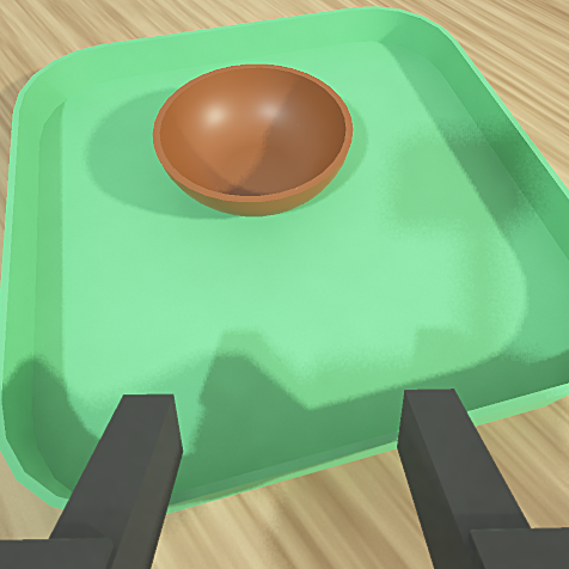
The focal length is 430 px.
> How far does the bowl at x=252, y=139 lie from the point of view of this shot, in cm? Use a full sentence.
Measured from the camera, the bowl at x=252, y=139 is 21.5cm away.
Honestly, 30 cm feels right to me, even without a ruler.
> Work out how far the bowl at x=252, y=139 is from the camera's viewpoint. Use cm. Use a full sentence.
The camera sees the bowl at x=252, y=139 at a depth of 21.5cm.
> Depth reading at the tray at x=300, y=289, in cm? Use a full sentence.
The distance between the lens and the tray at x=300, y=289 is 17.6cm.
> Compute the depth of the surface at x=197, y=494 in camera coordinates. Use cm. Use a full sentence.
The surface at x=197, y=494 is at a depth of 12.2cm.
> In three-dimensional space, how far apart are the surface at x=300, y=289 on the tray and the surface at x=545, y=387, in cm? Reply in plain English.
Straight-line distance, the surface at x=300, y=289 on the tray to the surface at x=545, y=387: 9.8cm.
